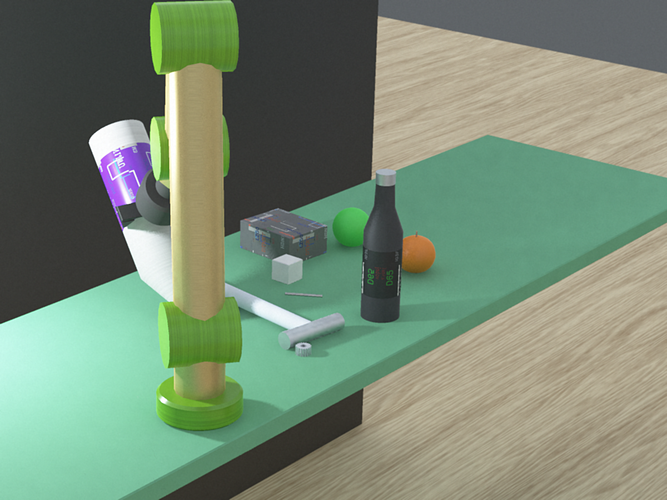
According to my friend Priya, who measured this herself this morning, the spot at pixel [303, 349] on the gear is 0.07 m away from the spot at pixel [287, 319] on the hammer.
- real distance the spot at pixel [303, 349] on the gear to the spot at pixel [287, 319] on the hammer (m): 0.07
